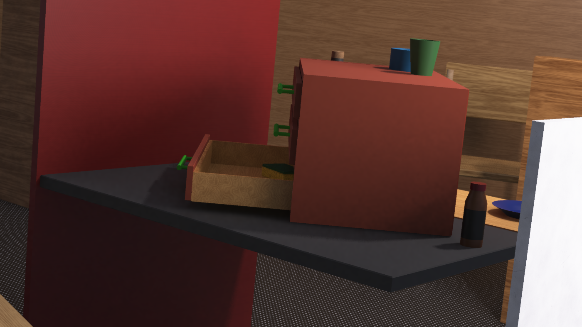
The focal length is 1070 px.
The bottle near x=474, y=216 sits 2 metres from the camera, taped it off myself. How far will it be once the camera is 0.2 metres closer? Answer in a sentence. It works out to 1.8 metres.
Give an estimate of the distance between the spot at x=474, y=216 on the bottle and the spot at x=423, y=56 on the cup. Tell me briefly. 0.45 metres
